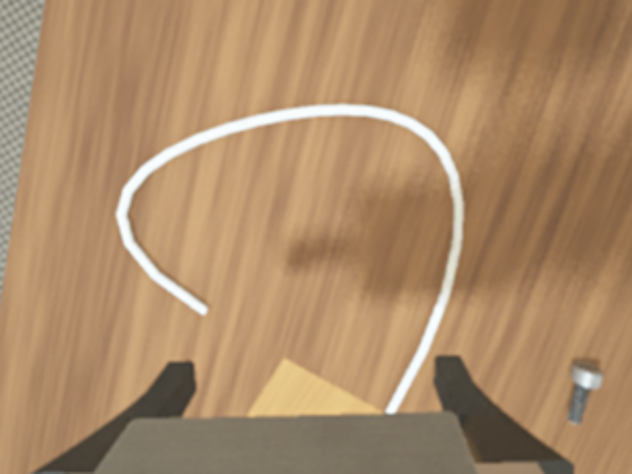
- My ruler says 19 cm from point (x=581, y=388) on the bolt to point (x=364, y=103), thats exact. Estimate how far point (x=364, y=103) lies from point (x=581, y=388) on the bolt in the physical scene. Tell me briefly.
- The straight-line distance between point (x=581, y=388) on the bolt and point (x=364, y=103) is 19 cm.
